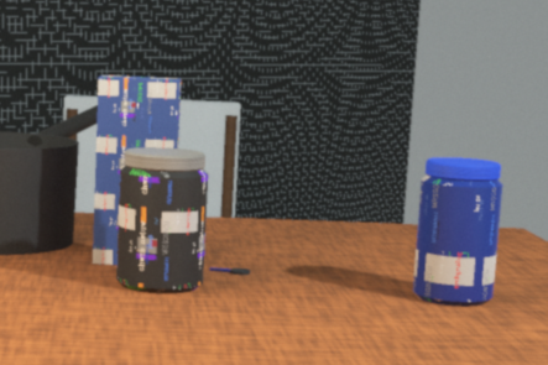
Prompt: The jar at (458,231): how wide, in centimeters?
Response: 7 cm

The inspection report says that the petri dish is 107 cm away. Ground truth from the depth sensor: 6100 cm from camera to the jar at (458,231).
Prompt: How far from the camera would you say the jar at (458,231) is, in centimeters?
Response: About 129 cm, going by the photo. Is 6100 cm a typo?

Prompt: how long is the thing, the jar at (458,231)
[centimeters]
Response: 14 cm

